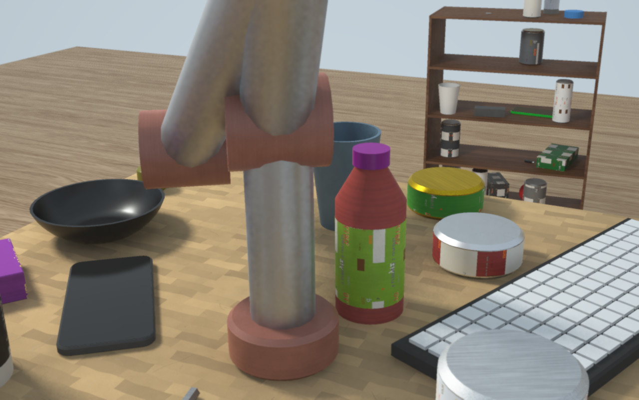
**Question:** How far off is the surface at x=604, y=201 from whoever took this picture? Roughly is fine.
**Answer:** About 318 centimeters from the camera.

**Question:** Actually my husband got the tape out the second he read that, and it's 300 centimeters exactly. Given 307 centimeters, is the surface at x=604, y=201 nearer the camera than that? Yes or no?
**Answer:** yes

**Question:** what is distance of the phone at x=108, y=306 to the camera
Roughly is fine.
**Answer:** The camera is 62 centimeters from the phone at x=108, y=306.

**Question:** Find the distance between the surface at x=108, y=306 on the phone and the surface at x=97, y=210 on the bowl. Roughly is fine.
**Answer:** It comes to 22 centimeters.

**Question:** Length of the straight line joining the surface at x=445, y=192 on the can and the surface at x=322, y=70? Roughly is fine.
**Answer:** 460 centimeters

